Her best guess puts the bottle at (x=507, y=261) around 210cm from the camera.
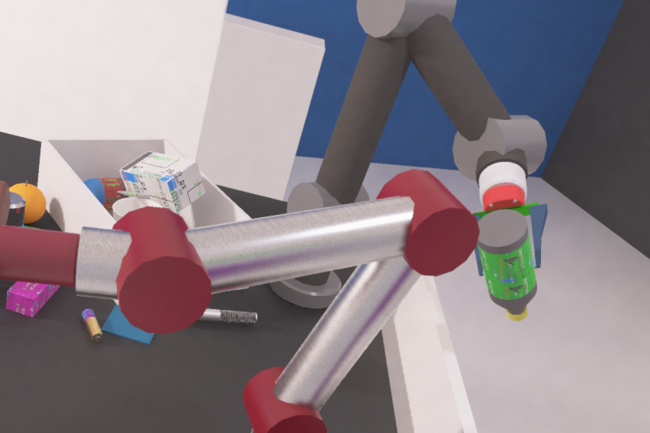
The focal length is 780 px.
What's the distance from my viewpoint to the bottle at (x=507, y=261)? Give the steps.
Actual span ~ 6.4 cm
Endpoints: (484, 269), (533, 261)
Span in pixels = sqrt((533 - 484)**2 + (269 - 261)**2) = 50 px
Distance from the camera = focal length * actual span / span in pixels = 780 * 6.4 / 50 = 99.8 cm
